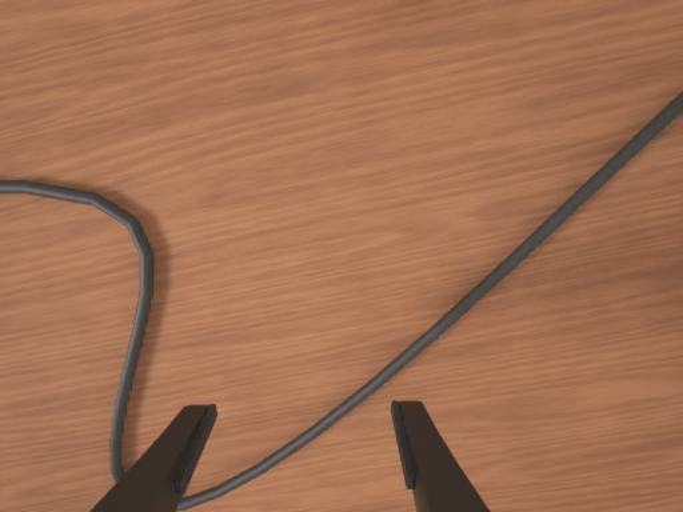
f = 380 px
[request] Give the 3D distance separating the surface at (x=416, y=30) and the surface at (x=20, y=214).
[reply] 16 cm
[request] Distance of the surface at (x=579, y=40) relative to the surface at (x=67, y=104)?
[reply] 17.7 cm
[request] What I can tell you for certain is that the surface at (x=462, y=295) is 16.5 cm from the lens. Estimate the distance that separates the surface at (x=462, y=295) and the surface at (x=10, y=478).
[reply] 24.8 cm
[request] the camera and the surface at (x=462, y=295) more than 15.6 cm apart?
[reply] Yes
